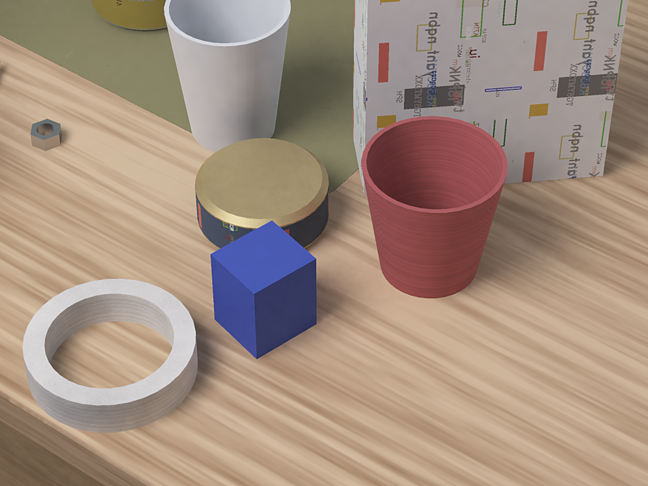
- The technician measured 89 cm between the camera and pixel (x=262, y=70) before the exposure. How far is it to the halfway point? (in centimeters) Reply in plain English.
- Going by the figure you gave, it's 44.5 cm.
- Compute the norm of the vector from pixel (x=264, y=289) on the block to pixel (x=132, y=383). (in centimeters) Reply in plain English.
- In the real scene, pixel (x=264, y=289) on the block and pixel (x=132, y=383) are separated by 7.7 cm, point to point.
